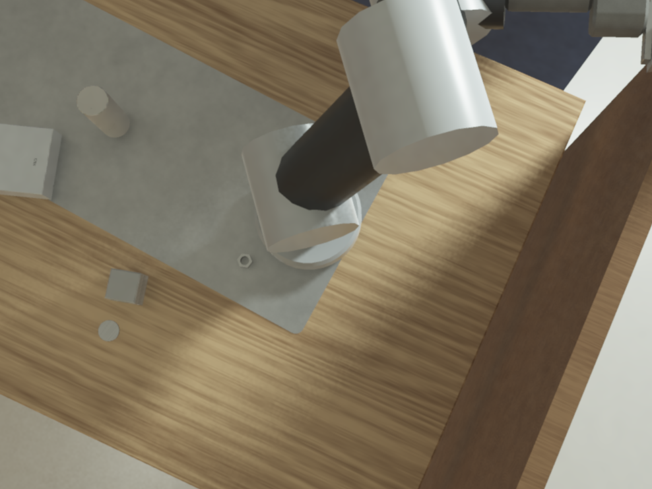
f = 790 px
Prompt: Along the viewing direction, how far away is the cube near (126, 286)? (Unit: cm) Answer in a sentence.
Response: The camera is 93.3cm from the cube near (126, 286).

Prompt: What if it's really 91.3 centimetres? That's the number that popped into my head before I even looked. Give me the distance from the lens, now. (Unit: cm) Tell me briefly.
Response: 93.3cm, roughly.

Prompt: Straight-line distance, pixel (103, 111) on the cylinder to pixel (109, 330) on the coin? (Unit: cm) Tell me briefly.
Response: Approximately 25.9cm.

